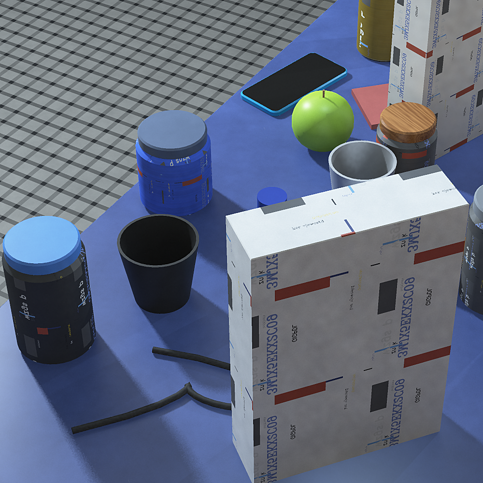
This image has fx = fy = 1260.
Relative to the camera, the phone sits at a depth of 1.64 metres.
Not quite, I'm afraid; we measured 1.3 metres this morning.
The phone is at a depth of 1.3 metres.
